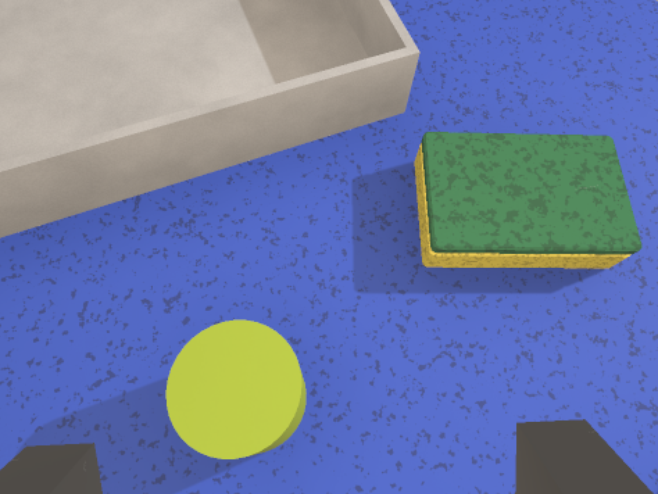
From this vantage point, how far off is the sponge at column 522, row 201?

19.5 cm

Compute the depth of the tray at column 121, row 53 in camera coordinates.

24.9 cm

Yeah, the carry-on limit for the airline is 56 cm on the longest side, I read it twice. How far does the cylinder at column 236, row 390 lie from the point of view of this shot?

14.3 cm

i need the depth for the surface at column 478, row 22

26.7 cm

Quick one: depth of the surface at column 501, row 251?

19 cm

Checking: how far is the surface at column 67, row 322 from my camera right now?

19.9 cm

